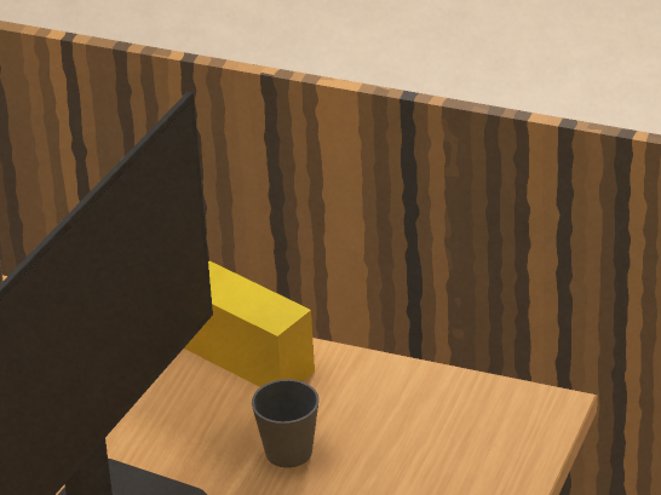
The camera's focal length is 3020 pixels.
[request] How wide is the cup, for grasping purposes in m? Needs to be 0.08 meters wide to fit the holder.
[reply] approx. 0.07 meters
